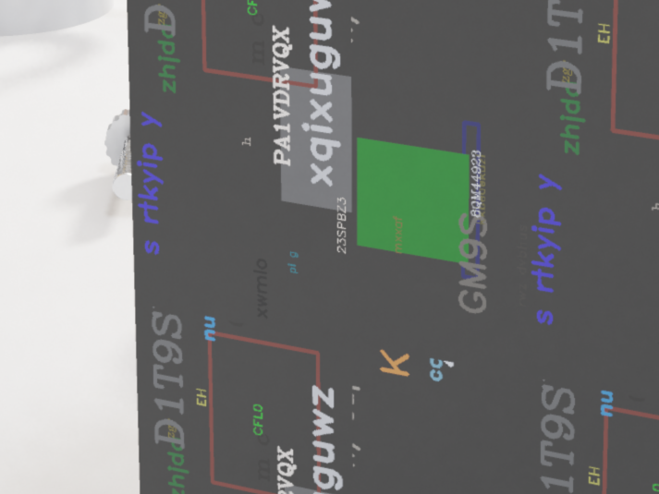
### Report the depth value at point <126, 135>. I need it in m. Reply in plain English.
Along the camera's viewing axis, point <126, 135> is 0.897 m out.

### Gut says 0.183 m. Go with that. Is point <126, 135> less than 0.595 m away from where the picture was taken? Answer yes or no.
no

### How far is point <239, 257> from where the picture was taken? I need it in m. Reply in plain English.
Point <239, 257> is at a depth of 0.58 m.

